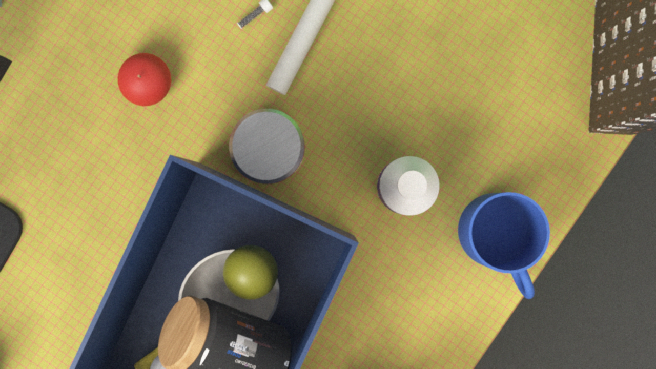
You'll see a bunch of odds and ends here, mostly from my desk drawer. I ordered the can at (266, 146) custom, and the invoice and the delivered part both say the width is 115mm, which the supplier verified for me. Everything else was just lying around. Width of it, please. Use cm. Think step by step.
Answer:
Physical size = 11.5 cm, as given
So the width is 11.5 cm.
